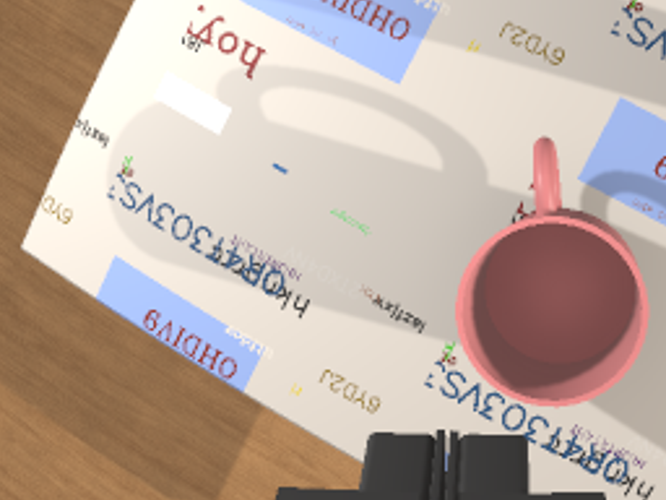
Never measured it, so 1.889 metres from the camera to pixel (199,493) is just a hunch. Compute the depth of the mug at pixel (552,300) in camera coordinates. Maybe 0.52 metres.
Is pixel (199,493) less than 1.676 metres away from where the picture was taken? Yes
